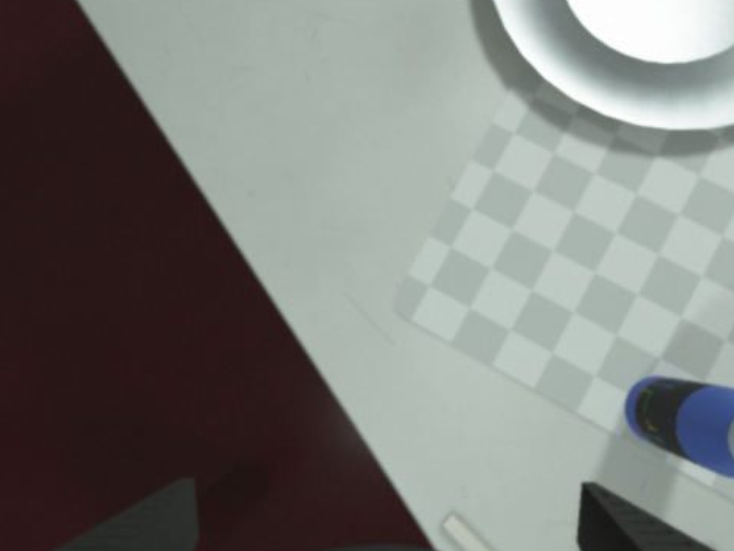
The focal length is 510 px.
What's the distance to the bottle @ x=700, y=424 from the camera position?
About 0.255 m.
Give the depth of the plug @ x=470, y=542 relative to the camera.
About 0.329 m.
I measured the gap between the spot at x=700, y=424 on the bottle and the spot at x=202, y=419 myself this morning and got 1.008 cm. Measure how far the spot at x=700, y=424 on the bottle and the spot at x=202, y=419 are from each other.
That 1.008 cm doesn't fit this picture. I'd estimate 1.008 m.
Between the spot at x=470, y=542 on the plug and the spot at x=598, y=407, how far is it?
About 0.121 m.
